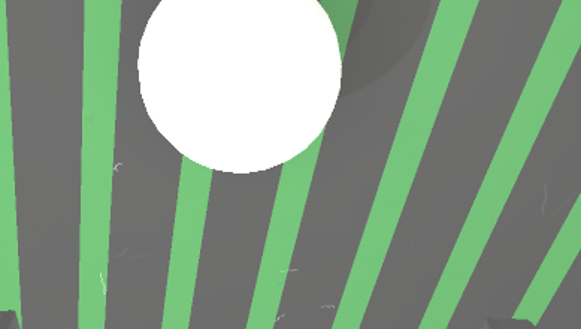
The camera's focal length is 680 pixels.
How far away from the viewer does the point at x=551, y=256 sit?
about 263 mm
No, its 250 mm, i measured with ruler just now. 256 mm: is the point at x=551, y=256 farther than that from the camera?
no
